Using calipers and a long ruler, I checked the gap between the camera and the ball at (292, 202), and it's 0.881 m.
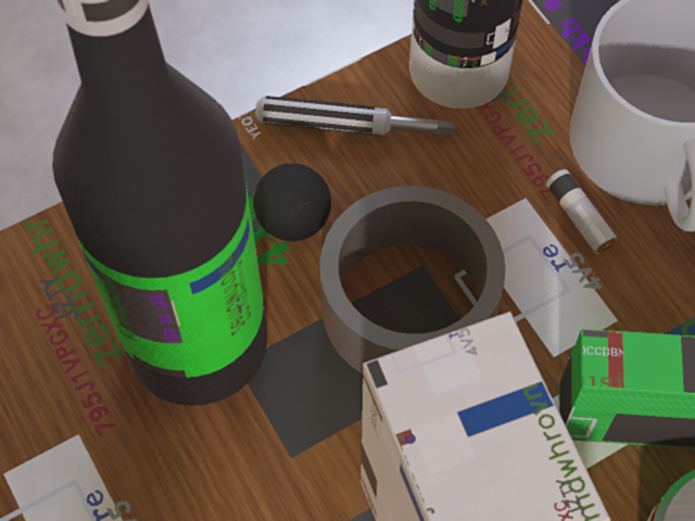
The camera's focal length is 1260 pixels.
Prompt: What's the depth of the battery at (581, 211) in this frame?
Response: Approximately 0.917 m.

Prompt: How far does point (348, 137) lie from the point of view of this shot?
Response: Approximately 0.968 m.

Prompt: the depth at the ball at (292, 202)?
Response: 0.881 m.

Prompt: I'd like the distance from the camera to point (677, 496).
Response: Approximately 0.791 m.

